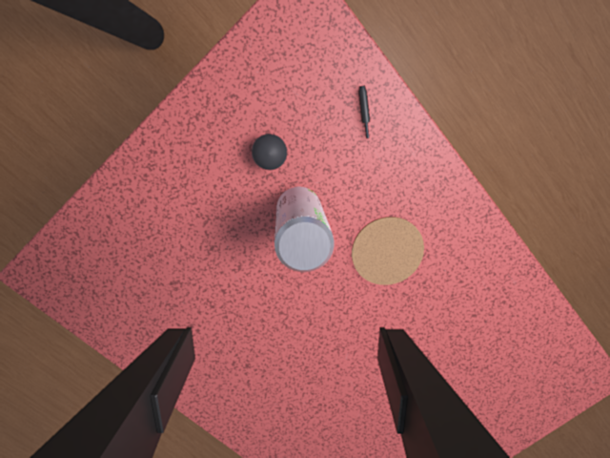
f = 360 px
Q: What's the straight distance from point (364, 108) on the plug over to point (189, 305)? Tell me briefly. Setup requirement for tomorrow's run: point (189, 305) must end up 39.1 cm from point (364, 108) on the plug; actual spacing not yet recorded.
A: 33 cm
